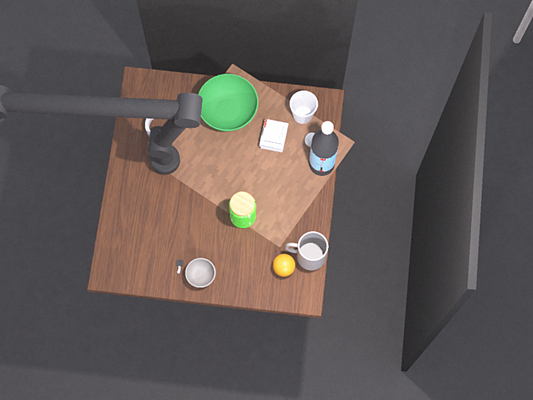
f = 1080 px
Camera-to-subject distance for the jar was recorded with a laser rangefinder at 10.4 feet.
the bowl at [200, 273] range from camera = 10.6 feet
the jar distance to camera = 10.4 feet
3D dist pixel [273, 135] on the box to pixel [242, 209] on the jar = 1 foot
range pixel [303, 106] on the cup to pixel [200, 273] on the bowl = 2 feet
